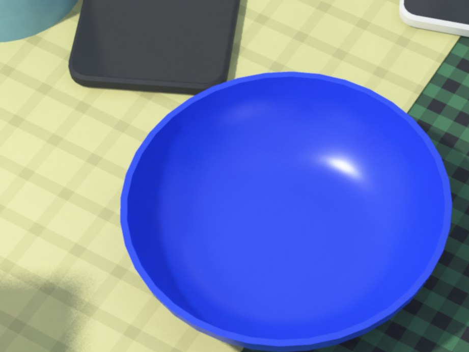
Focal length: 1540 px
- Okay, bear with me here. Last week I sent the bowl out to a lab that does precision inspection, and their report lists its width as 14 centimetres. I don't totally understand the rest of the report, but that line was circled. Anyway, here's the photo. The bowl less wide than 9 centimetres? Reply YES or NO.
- NO
